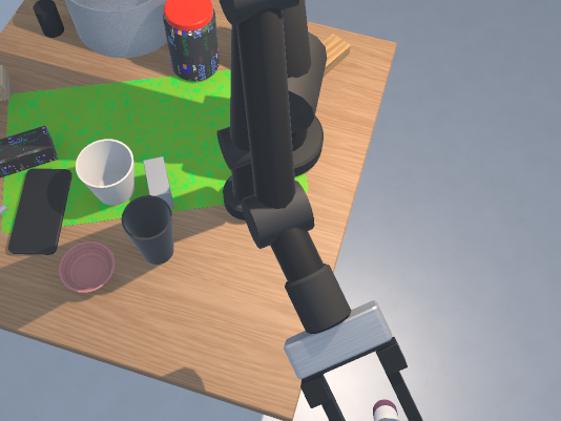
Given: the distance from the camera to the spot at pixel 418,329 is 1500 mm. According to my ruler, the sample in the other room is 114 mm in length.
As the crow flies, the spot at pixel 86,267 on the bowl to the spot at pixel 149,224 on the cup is 114 mm.
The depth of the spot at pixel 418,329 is 1500 mm.
